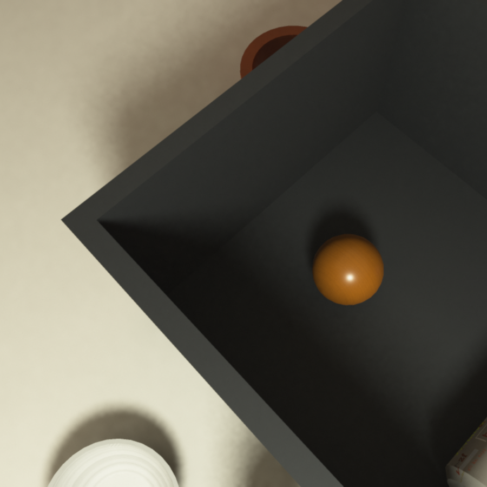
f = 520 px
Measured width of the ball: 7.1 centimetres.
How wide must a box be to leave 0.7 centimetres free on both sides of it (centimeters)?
8.5 centimetres
